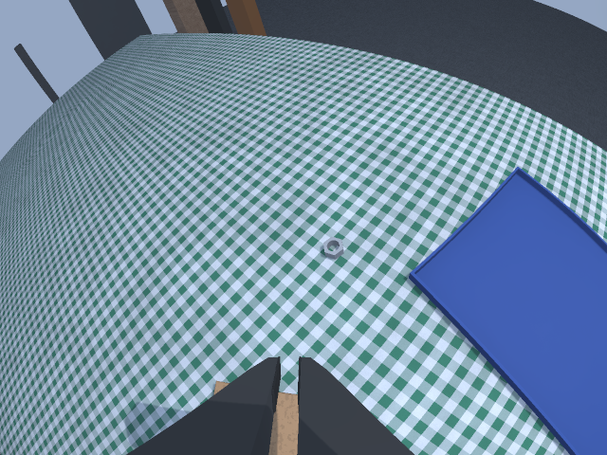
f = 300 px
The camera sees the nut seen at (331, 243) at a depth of 260 mm.
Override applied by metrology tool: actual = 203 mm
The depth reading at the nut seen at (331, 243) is 203 mm.
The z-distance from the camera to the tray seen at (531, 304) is 147 mm.
